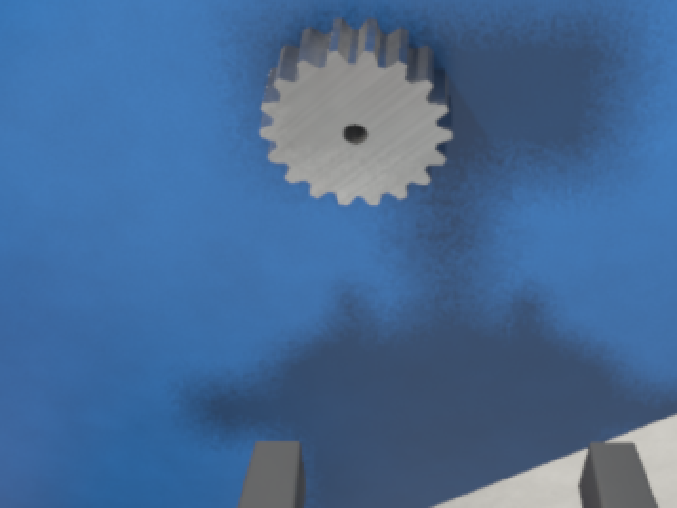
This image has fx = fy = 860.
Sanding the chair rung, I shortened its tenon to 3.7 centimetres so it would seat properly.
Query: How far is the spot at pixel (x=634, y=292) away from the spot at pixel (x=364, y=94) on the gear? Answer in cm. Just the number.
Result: 10.7
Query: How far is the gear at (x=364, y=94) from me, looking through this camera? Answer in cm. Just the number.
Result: 18.6
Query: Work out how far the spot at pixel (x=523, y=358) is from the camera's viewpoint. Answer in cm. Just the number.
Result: 26.6
